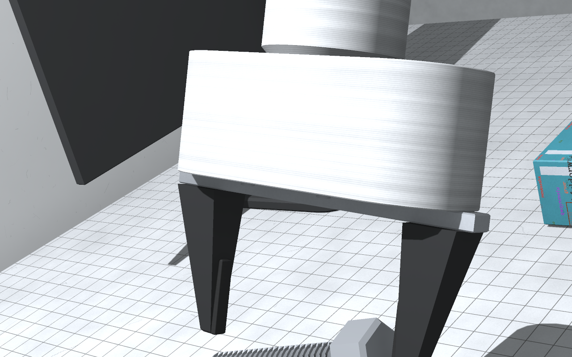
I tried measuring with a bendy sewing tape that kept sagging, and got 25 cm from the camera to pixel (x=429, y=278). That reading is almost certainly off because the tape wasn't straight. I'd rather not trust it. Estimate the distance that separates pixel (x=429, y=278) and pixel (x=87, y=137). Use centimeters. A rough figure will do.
37

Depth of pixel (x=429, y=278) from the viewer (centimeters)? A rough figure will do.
31

